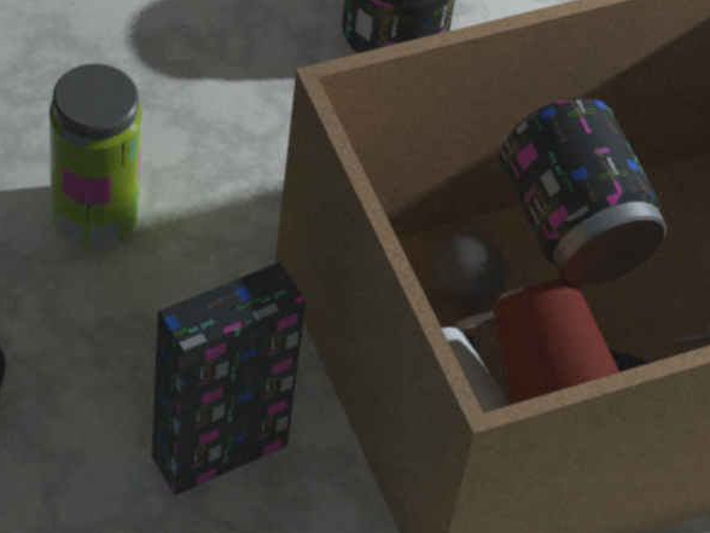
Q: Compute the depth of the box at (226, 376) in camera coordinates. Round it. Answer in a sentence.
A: Measured from the camera, the box at (226, 376) is 157 cm away.
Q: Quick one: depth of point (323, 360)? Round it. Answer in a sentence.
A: The depth of point (323, 360) is 174 cm.
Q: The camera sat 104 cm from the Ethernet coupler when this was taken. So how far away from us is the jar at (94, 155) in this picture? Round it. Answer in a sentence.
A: The distance between the lens and the jar at (94, 155) is 168 cm.
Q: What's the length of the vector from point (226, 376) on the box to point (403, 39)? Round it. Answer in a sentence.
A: Measured in 3D, the distance from point (226, 376) on the box to point (403, 39) is 41 cm.
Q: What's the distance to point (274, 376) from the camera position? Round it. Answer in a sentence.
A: Measured from the camera, point (274, 376) is 161 cm away.
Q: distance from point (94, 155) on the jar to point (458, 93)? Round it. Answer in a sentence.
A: Point (94, 155) on the jar and point (458, 93) are 26 cm apart.
